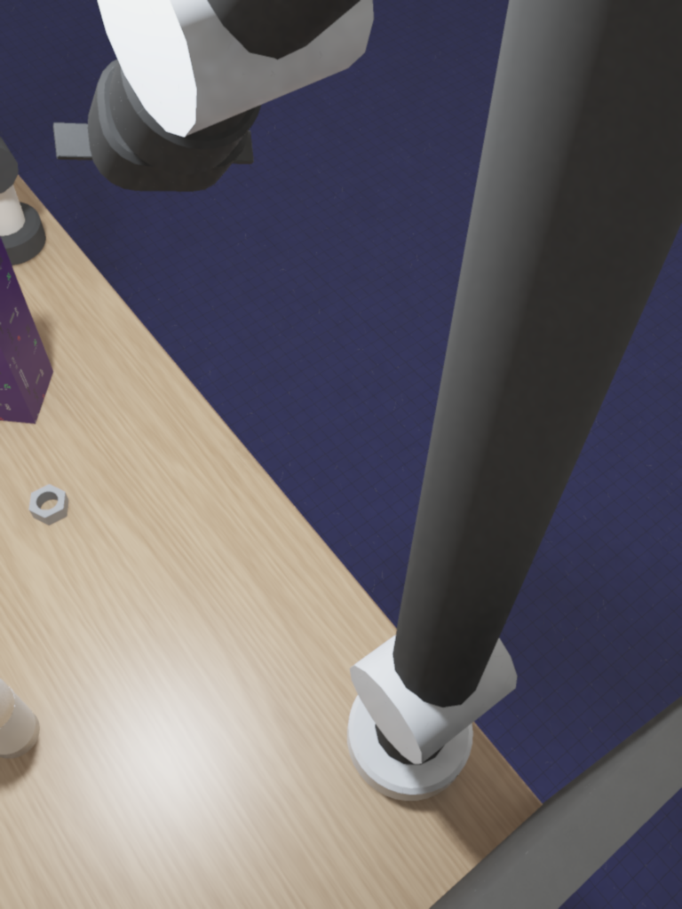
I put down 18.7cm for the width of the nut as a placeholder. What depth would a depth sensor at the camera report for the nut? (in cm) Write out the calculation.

Actual size: about 3.6 cm
Edge pixels: (31, 513), (66, 496)
Apparent size = sqrt((66 - 31)^2 + (513 - 496)^2) = 39 px
Focal length: about 860 px
Depth = focal length * actual size / apparent size = 860 * 3.6 / 39 = 79.4 cm
